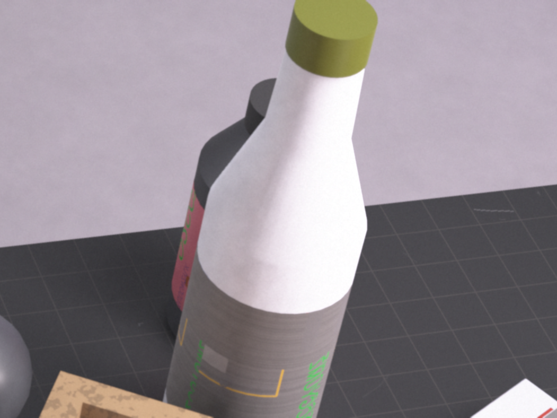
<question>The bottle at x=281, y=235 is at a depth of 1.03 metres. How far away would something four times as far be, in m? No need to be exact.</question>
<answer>4.12 metres</answer>
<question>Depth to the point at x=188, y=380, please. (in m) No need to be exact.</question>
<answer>approx. 1.09 metres</answer>
